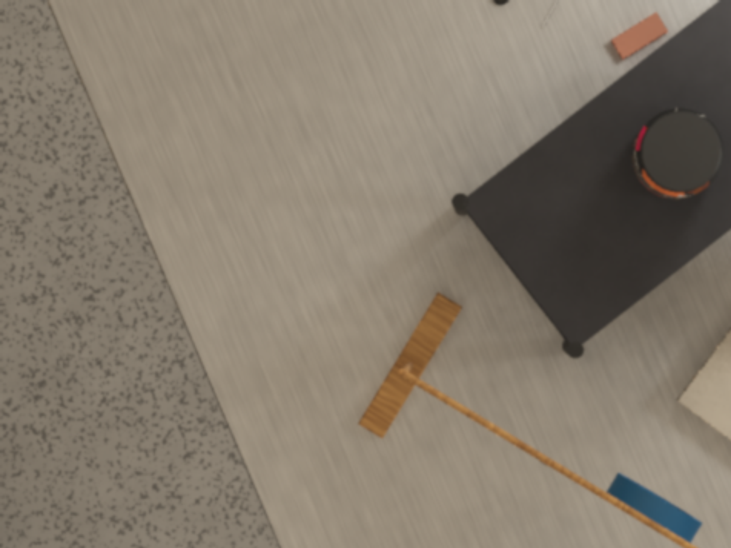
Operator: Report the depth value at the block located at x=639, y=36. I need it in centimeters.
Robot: 376 cm
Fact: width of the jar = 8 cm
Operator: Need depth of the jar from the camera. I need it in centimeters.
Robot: 324 cm
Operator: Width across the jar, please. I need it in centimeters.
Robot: 8 cm
